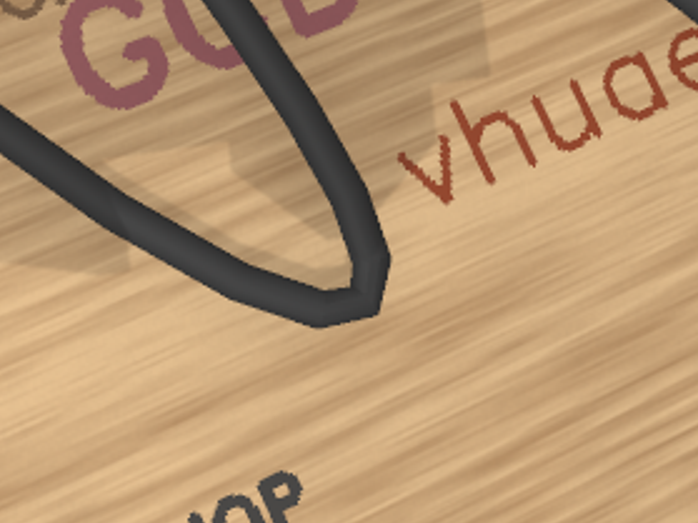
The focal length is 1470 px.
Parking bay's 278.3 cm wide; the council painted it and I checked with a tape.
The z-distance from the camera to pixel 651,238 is 21.8 cm.
